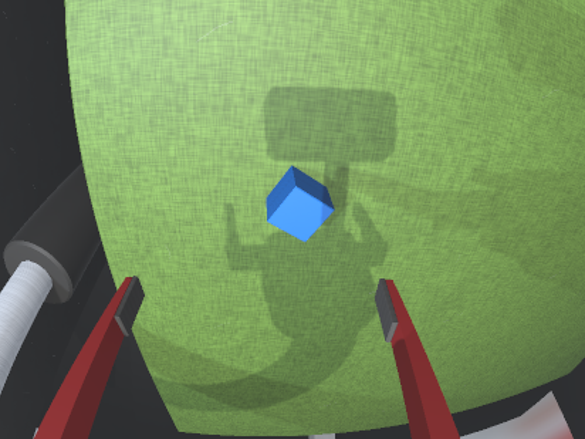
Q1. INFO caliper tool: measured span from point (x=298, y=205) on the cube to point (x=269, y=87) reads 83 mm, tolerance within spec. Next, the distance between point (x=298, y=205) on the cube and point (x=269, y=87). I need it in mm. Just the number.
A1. 83

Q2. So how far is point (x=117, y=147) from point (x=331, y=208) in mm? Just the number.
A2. 167

